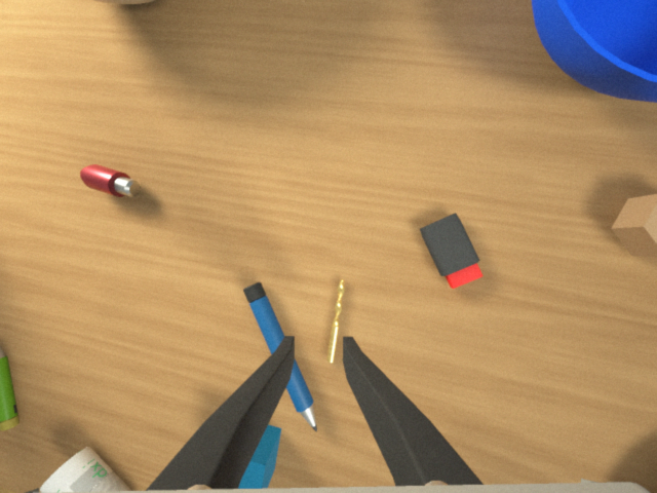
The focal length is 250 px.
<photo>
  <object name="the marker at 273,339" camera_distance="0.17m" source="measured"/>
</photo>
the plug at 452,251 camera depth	0.158m
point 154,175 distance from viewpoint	0.195m
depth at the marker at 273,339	0.17m
